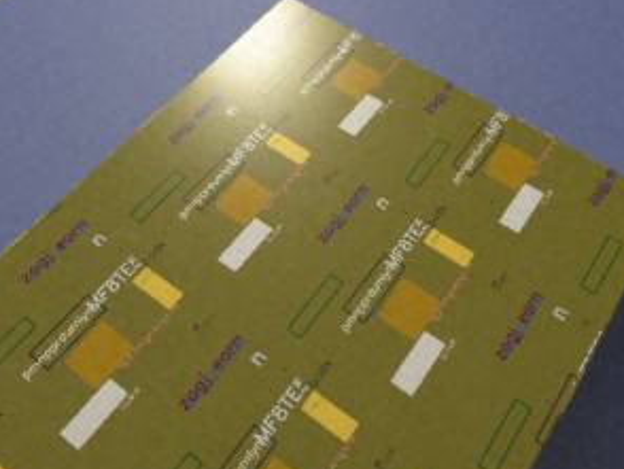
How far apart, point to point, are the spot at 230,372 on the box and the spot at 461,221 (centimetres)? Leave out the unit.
7.3
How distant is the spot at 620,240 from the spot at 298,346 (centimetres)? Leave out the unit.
9.1
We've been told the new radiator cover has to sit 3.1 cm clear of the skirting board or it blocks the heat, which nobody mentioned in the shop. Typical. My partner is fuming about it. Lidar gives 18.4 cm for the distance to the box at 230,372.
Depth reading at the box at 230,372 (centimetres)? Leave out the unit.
18.4
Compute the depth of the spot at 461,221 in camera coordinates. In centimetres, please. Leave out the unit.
20.4
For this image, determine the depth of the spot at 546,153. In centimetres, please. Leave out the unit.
21.5
